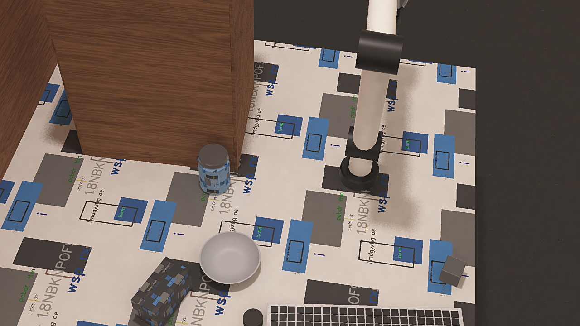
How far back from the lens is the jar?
1.83 m from the camera.
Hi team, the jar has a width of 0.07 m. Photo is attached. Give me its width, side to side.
I'll go with the given 0.07 m.
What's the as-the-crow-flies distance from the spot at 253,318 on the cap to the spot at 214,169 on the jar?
I get 0.35 m.
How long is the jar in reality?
0.12 m end to end.
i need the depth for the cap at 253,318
The camera is 1.62 m from the cap at 253,318.
